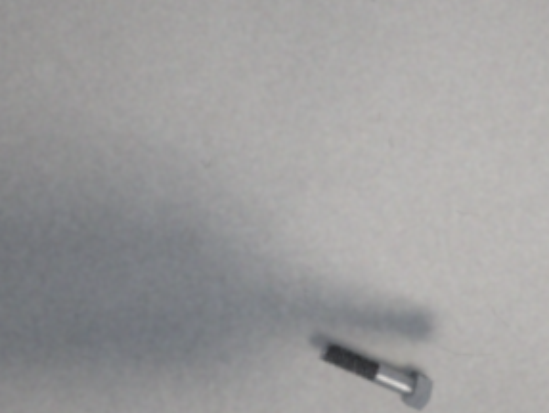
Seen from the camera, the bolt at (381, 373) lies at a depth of 16.6 centimeters.
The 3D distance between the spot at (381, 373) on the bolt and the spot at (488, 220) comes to 7.1 centimeters.
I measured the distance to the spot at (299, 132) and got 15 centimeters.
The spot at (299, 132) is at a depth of 15 centimeters.
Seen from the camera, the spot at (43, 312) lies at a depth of 19.9 centimeters.
